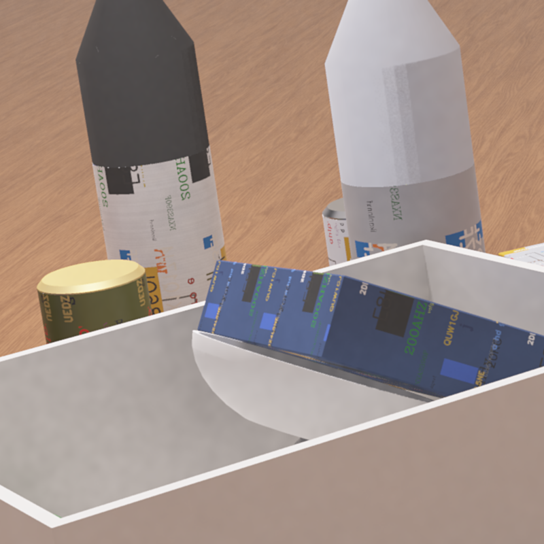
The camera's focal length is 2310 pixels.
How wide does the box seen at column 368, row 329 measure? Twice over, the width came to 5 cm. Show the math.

Actual size ≈ 5.0 cm (your figure)
There's nothing to calculate: the width is 5.0 cm.
